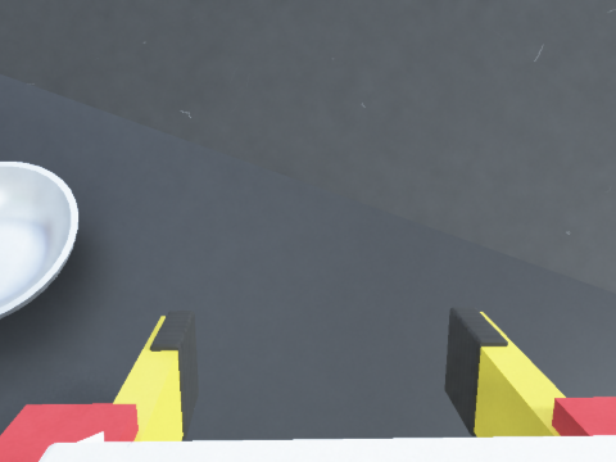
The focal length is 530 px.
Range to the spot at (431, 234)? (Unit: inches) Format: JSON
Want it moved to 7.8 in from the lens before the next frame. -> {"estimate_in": 10.3}
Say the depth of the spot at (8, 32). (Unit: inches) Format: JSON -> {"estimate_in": 13.9}
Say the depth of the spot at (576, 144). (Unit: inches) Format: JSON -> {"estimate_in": 11.9}
